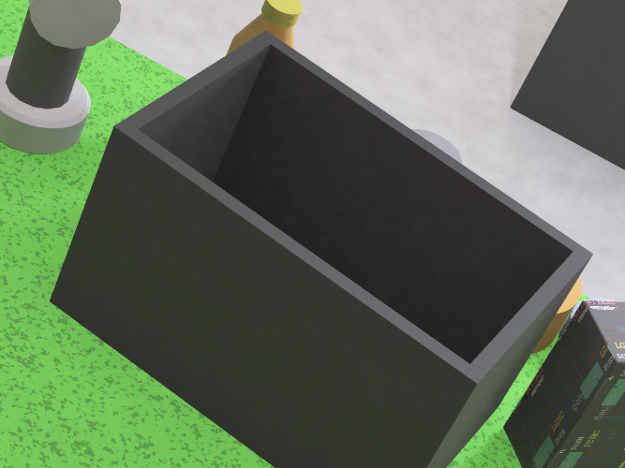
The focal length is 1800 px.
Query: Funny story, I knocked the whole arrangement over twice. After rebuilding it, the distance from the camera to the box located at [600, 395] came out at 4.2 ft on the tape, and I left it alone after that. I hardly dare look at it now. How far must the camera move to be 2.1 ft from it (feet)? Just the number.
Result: 2.1
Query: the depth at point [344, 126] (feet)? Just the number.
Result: 4.4
